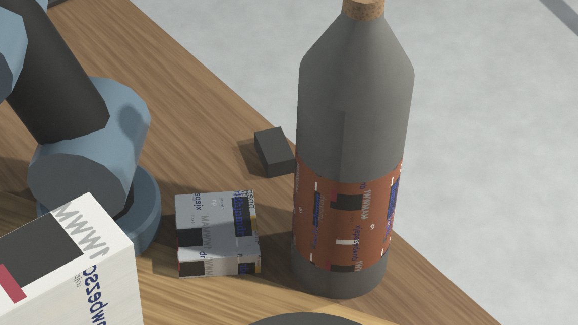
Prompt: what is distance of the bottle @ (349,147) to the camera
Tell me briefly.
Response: The depth is 843 mm.

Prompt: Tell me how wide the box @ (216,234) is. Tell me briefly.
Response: 73 mm

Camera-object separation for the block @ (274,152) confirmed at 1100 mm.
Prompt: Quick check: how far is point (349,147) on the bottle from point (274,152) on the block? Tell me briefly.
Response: Straight line: 248 mm.

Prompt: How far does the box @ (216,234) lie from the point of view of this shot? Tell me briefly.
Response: It's 1020 mm away.

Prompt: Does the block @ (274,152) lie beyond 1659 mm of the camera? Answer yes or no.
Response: No

